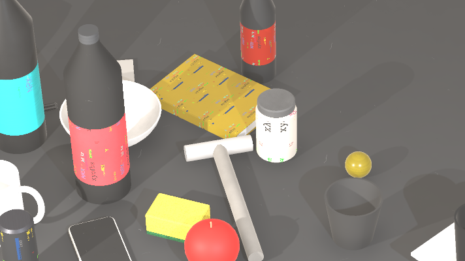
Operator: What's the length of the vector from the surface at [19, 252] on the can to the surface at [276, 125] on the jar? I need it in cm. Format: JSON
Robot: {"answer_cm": 48}
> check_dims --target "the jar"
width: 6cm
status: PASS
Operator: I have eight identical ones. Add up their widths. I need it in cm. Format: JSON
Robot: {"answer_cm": 48}
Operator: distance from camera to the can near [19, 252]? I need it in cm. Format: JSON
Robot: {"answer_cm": 226}
